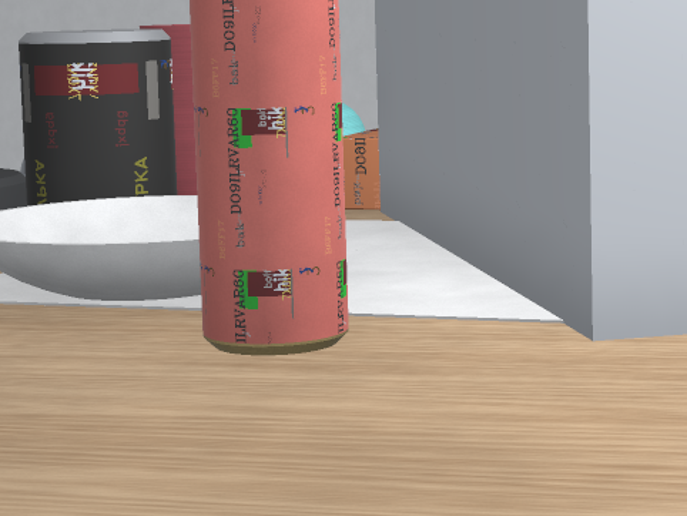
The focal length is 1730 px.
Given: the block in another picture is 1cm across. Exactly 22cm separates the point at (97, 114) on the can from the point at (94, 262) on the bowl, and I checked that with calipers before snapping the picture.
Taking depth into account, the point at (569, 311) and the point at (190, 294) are 23.3cm apart.
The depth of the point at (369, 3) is 709.6cm.
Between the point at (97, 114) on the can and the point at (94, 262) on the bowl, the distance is 22cm.
